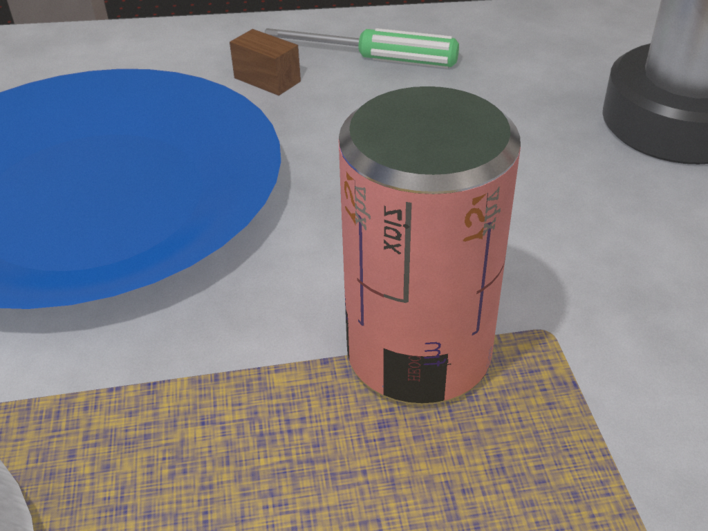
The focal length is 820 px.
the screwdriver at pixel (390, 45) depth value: 57.1 cm
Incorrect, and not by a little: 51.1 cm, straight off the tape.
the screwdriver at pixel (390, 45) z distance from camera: 51.1 cm
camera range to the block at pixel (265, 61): 48.6 cm
